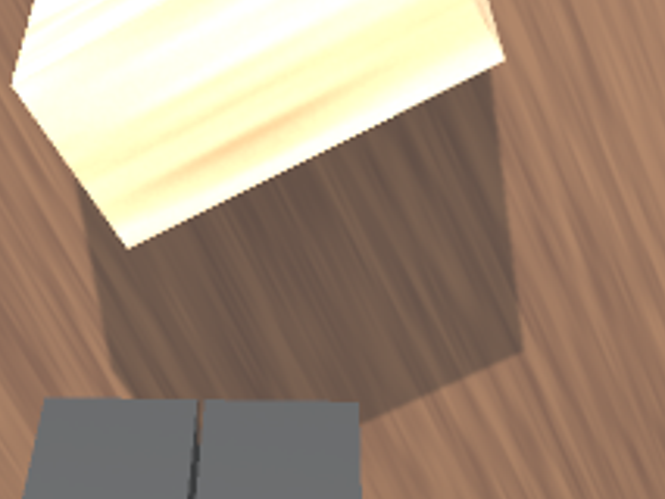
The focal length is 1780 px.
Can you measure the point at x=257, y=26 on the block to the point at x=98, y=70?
22 mm.
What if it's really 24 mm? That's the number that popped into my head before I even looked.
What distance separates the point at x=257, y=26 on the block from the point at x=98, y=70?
22 mm.
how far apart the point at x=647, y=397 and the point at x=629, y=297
21 mm.
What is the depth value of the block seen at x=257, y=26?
229 mm.
